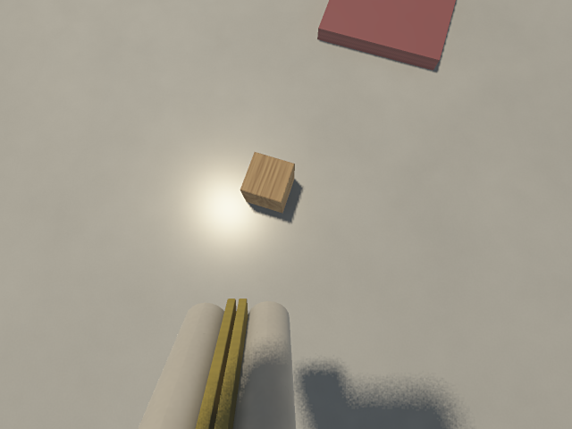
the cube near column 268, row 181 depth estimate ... 177 millimeters
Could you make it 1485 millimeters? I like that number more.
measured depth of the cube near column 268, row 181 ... 177 millimeters
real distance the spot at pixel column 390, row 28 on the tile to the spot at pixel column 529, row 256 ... 171 millimeters
